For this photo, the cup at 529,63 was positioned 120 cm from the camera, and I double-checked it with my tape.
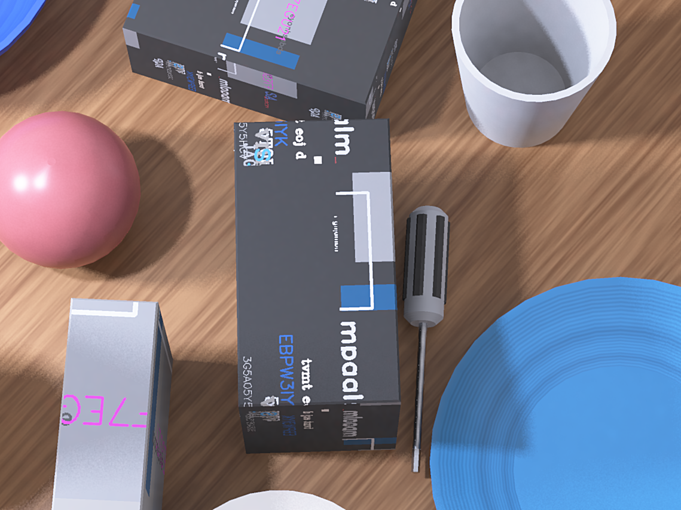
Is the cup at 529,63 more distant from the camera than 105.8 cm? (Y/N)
Y.

